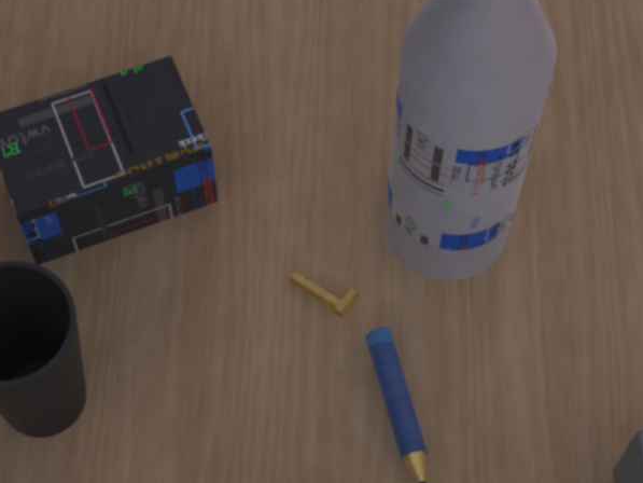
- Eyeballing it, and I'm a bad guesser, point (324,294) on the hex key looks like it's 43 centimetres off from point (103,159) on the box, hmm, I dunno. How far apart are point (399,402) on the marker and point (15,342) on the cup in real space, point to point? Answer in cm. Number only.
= 21.8
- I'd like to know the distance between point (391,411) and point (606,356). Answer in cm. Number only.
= 13.4
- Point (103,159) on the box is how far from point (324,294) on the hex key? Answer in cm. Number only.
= 15.2
